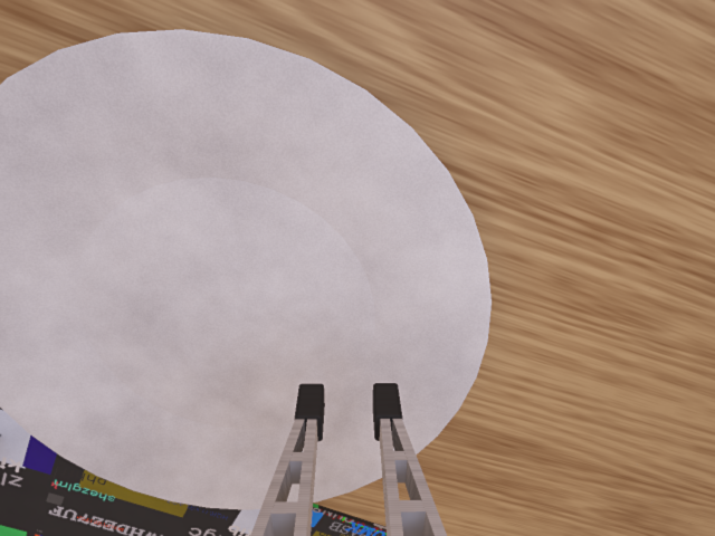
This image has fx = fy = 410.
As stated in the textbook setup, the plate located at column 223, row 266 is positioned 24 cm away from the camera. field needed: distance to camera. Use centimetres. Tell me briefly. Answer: It's 24 cm away.
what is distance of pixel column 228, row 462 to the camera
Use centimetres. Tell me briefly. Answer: That's 30 cm.
